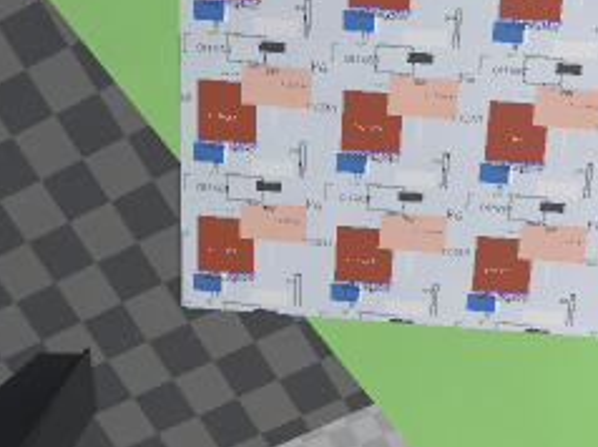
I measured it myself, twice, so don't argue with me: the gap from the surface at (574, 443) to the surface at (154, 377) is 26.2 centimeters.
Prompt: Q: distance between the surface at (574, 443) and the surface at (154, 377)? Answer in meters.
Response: 0.262 meters

